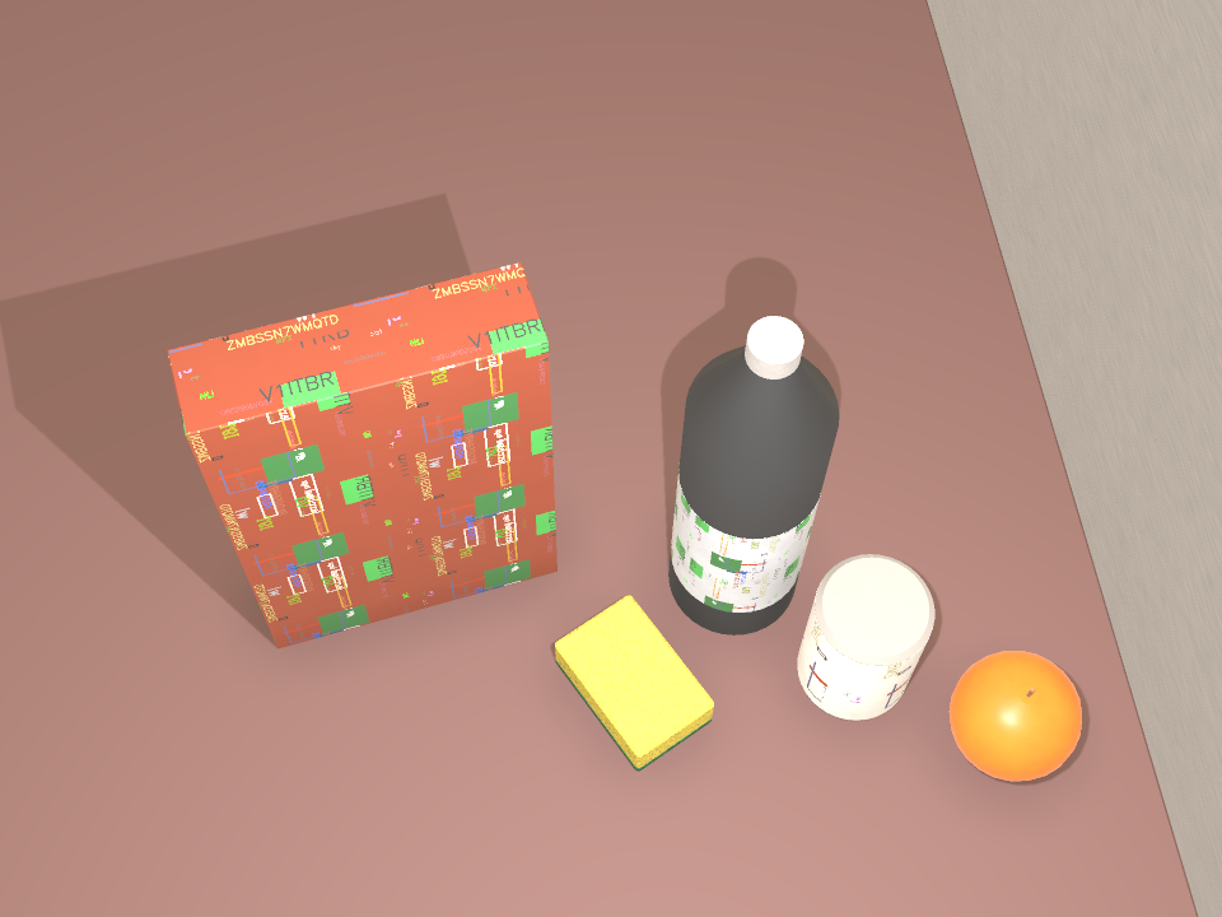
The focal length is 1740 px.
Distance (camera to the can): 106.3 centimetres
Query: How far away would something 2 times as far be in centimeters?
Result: 212.6 centimetres
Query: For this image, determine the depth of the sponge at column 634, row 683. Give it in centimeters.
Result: ~112.9 centimetres
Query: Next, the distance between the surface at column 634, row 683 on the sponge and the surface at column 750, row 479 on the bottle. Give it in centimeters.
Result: ~21.4 centimetres
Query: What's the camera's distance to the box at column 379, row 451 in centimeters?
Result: ~97.8 centimetres
